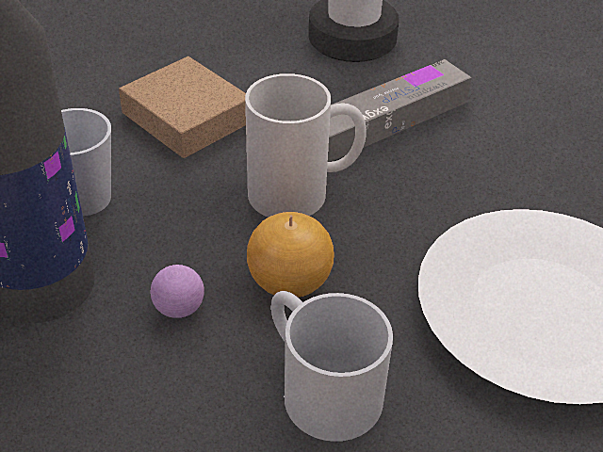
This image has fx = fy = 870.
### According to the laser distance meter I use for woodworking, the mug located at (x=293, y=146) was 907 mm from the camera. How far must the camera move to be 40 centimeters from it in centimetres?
50.7 centimeters

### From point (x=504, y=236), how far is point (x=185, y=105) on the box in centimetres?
41.4 centimeters

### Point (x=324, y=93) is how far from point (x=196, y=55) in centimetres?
35.1 centimeters

